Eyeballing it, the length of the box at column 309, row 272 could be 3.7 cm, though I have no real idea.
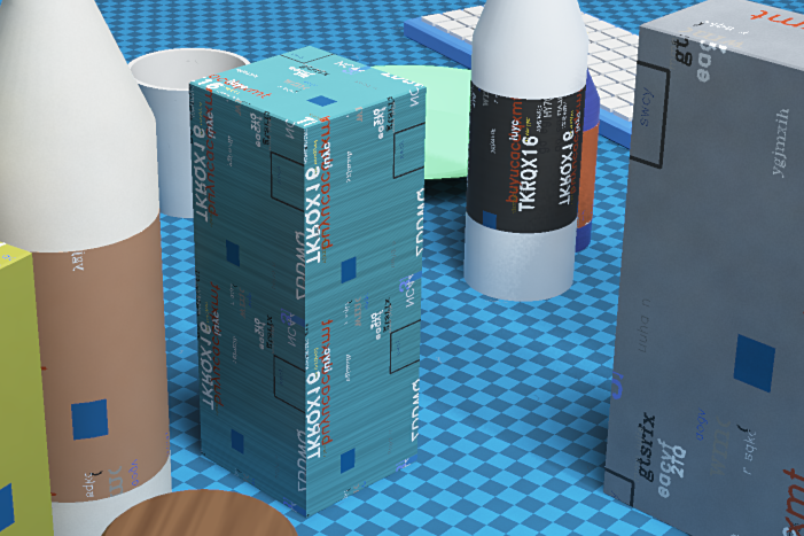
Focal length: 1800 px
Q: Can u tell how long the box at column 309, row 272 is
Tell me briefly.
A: The longest visible dimension of the box at column 309, row 272 is 20 cm.
